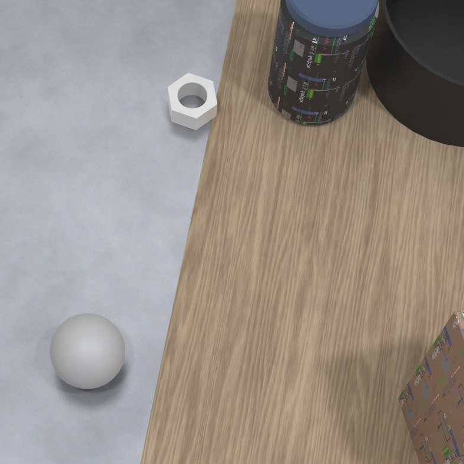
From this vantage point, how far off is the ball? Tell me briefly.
Measured from the camera, the ball is 34.4 inches away.
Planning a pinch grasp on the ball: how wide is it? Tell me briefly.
Measured across, the ball comes to 2.2 inches.
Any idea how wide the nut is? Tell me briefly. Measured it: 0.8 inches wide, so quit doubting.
In reality, the nut is 0.8 inches wide.
